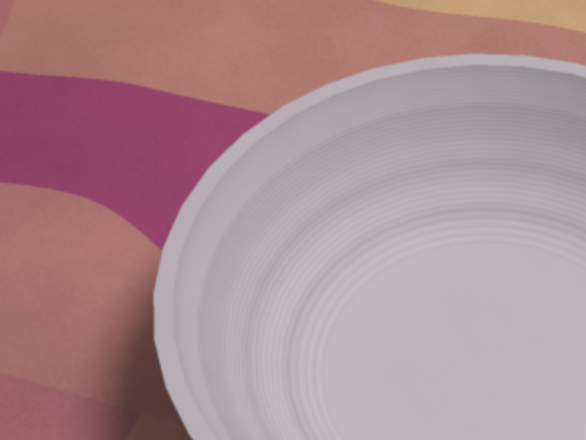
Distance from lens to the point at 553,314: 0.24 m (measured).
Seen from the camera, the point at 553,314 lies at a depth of 0.24 m.
